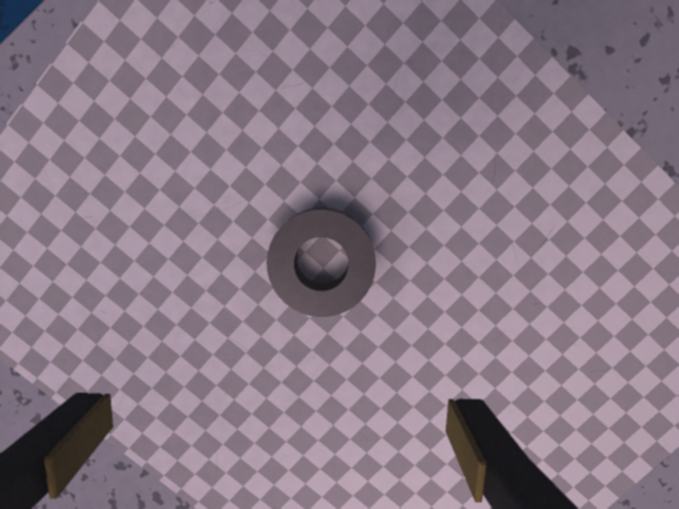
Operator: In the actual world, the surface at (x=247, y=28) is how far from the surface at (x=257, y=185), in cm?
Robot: 8.8 centimetres
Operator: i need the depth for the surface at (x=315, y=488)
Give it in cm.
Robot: 30.9 centimetres
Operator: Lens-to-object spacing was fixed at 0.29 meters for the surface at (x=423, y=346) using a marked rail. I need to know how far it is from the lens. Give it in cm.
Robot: 29 centimetres
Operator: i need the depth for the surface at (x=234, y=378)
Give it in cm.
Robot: 29.6 centimetres
